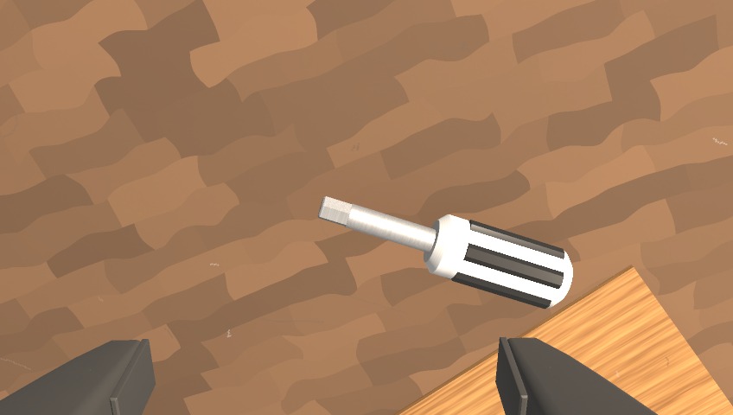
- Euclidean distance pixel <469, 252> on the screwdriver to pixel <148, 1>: 133 millimeters
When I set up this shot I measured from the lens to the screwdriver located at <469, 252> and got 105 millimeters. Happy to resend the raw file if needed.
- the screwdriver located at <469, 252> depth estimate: 105 millimeters
